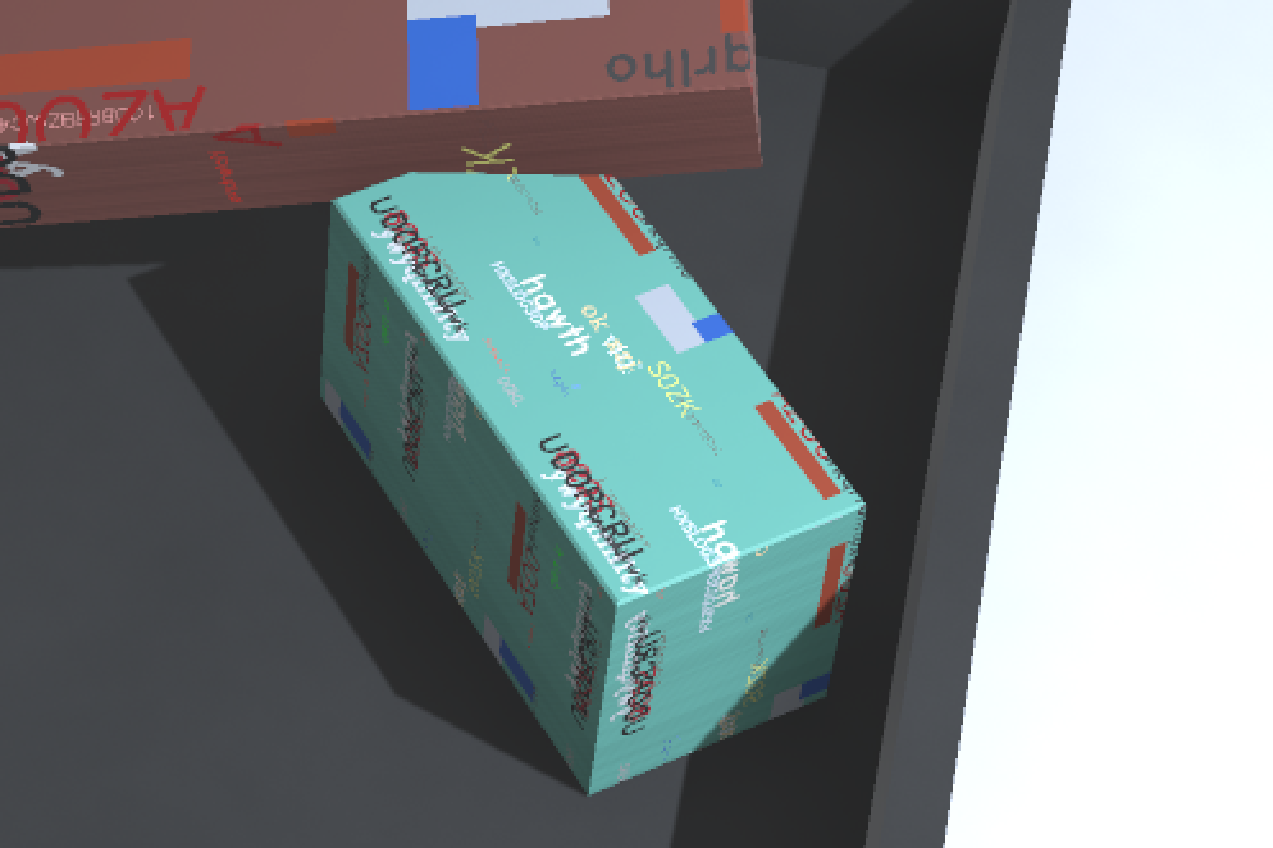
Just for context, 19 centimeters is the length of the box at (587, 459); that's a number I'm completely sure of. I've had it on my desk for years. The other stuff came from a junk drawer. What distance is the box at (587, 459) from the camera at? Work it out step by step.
True span = 19.0 cm (as stated)
Edge pixels: (407, 174), (773, 719)
Span in pixels = sqrt((773 - 407)^2 + (719 - 174)^2) = 656 px
Focal length: about 4170 px
Depth = focal length * true span / span in pixels = 4170 * 19.0 / 656 = 120.8 cm
